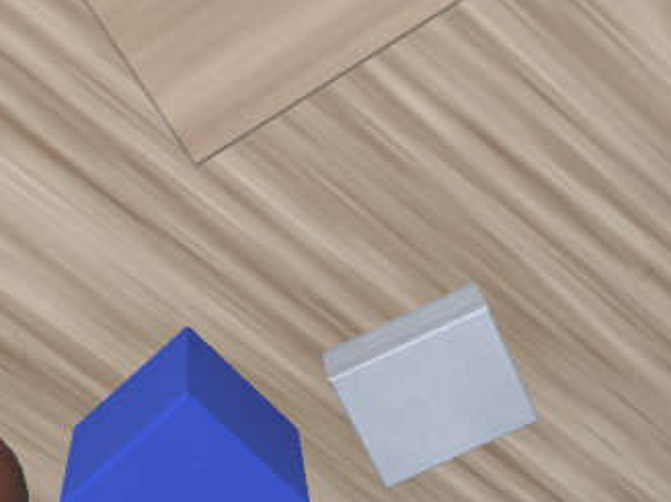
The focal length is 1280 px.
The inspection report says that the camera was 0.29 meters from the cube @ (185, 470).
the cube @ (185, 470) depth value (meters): 0.29
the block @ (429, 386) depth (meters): 0.316
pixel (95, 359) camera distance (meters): 0.323
